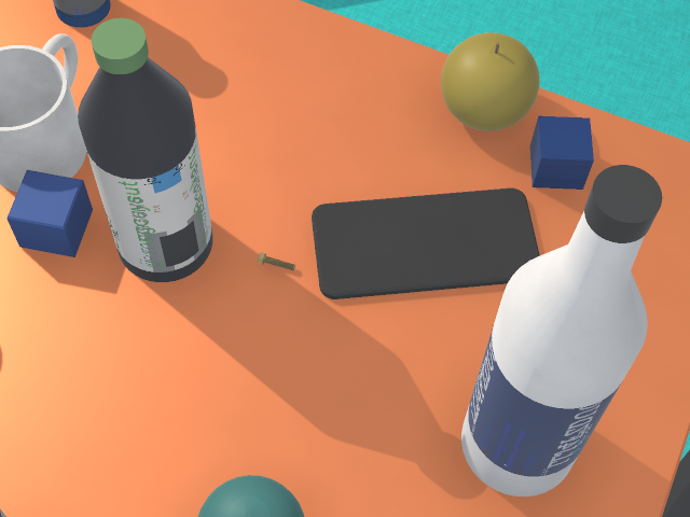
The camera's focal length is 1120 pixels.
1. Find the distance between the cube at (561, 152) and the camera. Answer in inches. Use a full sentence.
Relative to the camera, the cube at (561, 152) sits at a depth of 32 in.
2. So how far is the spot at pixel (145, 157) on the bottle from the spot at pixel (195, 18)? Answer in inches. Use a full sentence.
Between the spot at pixel (145, 157) on the bottle and the spot at pixel (195, 18), the distance is 11.4 in.
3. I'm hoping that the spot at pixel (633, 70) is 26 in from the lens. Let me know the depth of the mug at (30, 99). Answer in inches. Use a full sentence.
The z-distance from the camera to the mug at (30, 99) is 33.5 in.
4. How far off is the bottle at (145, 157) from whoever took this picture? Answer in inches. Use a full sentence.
The camera is separated from the bottle at (145, 157) by 26.2 in.
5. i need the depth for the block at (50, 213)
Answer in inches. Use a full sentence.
The distance from the camera to the block at (50, 213) is 30.5 in.
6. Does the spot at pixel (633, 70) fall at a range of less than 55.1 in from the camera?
no
